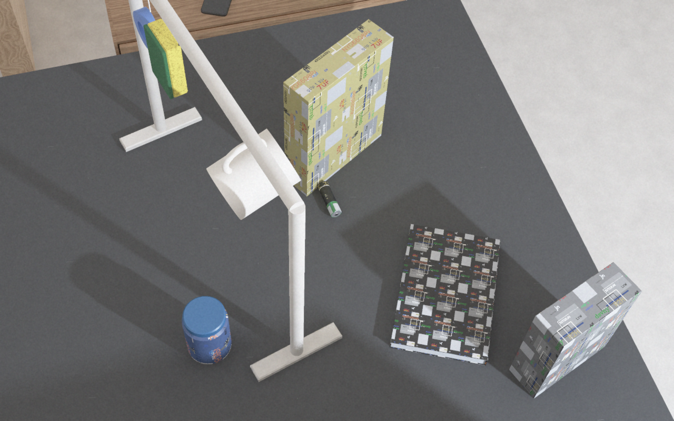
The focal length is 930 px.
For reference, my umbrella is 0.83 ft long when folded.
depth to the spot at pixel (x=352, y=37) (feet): 5.2
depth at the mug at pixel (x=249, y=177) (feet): 4.2
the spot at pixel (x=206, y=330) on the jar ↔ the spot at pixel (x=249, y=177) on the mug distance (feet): 1
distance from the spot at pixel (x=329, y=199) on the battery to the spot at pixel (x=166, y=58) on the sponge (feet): 1.5
